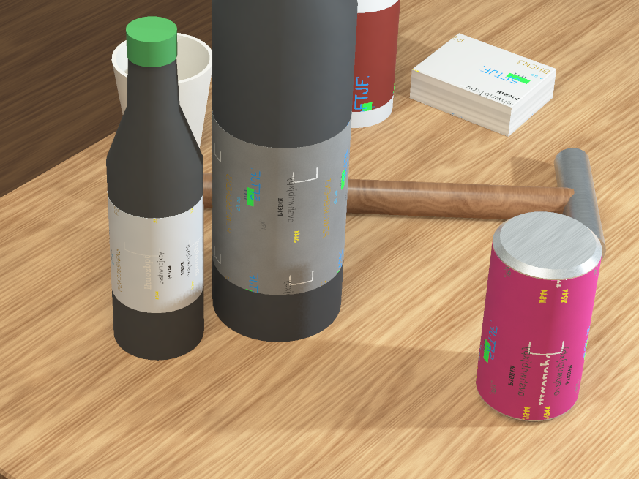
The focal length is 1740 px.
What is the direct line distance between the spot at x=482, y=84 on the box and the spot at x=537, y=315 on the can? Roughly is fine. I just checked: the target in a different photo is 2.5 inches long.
14 inches

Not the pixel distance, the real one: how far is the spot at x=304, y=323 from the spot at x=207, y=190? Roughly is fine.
6 inches

